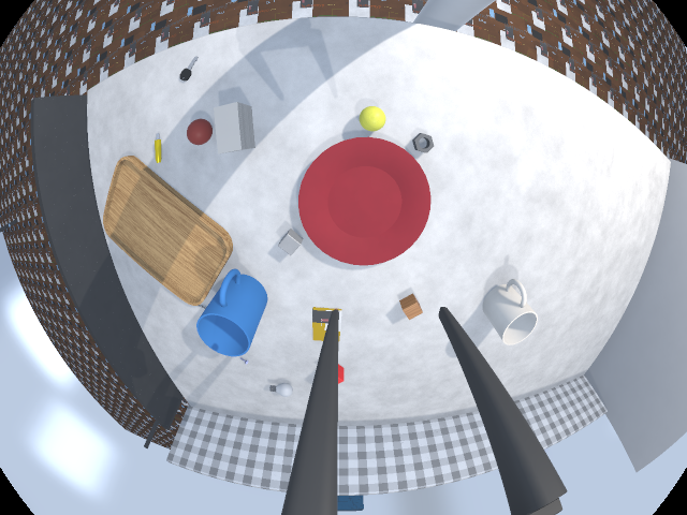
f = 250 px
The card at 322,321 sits 46 cm from the camera.
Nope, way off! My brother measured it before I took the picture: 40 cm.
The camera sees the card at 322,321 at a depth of 40 cm.
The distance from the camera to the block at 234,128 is 23 cm.
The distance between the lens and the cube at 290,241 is 31 cm.
